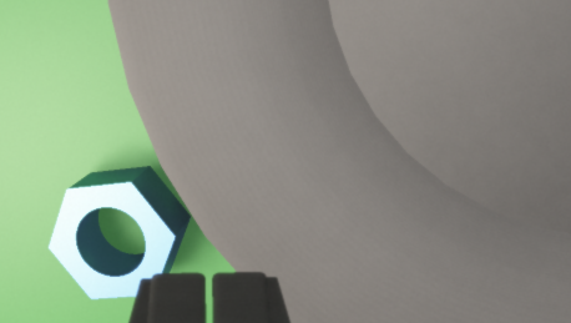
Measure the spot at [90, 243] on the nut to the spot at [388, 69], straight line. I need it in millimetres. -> 95
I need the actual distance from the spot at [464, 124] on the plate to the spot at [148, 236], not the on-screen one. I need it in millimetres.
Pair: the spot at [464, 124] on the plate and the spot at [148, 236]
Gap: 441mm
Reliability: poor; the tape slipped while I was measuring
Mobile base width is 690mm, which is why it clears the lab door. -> 86
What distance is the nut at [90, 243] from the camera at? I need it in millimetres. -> 219
